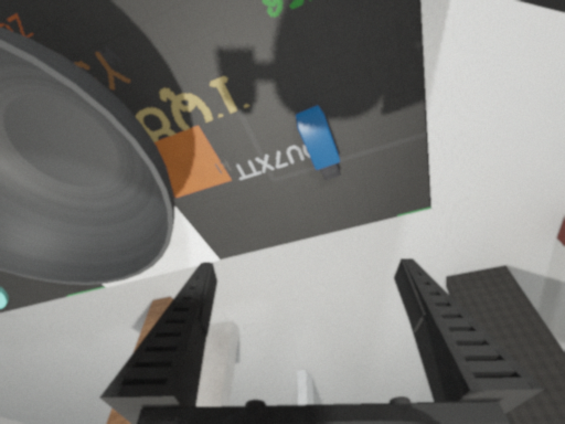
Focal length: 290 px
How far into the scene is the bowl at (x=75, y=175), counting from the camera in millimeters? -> 216 millimetres.
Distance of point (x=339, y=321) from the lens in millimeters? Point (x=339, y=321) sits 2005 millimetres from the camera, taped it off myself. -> 2005 millimetres.
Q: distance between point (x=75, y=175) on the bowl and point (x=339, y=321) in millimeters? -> 2012 millimetres.
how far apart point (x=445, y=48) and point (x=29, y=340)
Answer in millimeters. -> 3170 millimetres.
